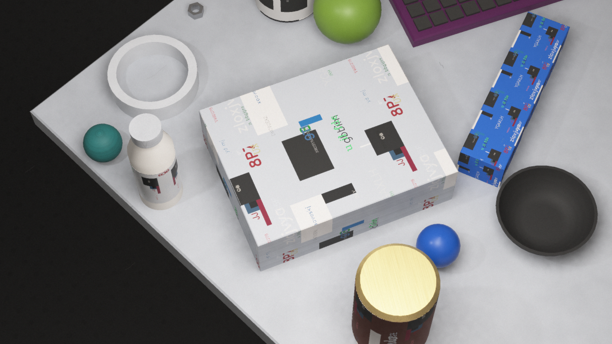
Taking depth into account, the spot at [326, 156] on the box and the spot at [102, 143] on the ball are 22.7 cm apart.
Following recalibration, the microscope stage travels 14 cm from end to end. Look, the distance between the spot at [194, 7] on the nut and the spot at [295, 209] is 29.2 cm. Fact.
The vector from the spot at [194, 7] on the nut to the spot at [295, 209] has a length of 29.2 cm.
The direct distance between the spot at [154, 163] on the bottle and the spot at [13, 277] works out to 96.2 cm.
